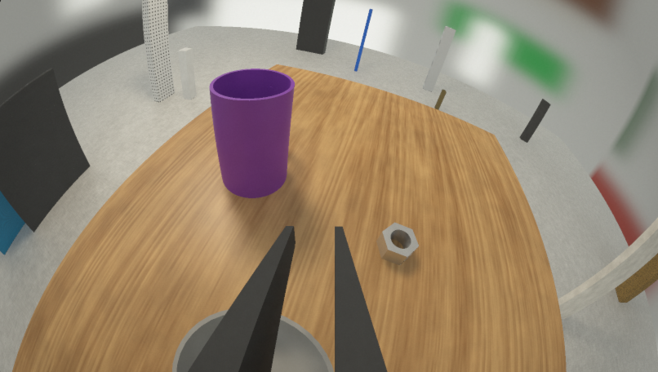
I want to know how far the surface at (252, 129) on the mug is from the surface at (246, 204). approx. 0.081 m
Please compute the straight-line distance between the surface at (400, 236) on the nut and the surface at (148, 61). approx. 2.06 m
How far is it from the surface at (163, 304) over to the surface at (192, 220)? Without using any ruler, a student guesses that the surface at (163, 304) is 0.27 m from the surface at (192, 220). approx. 0.083 m
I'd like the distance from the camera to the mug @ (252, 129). approx. 0.172 m
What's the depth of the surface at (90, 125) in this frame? approx. 1.217 m
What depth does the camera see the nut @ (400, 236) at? approx. 0.216 m
